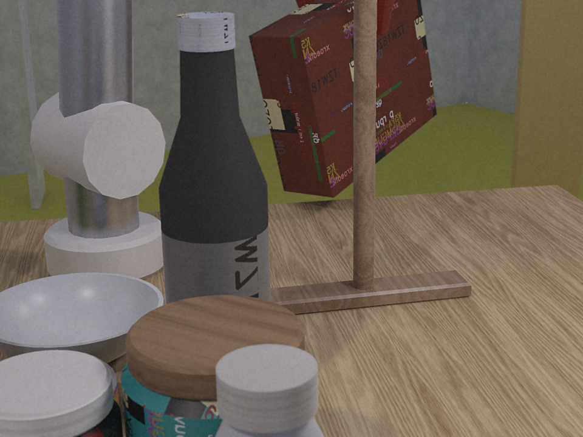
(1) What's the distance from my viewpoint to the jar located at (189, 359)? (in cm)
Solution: Looks like 38.7 centimeters.
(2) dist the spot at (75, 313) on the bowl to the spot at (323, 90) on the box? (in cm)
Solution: Around 31.7 centimeters.
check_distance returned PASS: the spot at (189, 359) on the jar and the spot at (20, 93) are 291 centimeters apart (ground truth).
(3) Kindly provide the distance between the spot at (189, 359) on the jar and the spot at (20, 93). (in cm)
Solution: Straight line: 291 centimeters.
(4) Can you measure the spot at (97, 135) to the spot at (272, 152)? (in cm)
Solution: 325.8 centimeters
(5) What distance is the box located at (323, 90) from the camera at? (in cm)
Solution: That's 78.7 centimeters.
